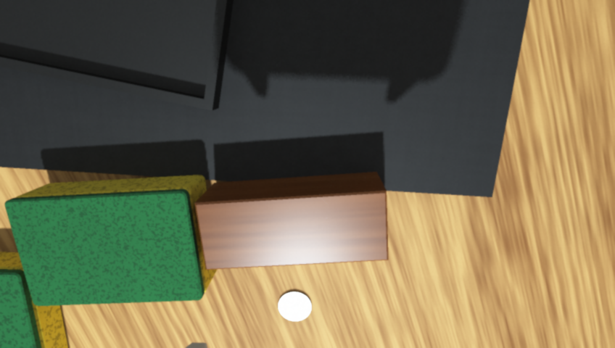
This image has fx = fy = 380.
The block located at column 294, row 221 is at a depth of 20.3 cm.
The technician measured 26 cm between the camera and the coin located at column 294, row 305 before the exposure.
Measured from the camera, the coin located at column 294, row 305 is 26 cm away.
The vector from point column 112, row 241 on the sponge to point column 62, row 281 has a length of 4.2 cm.
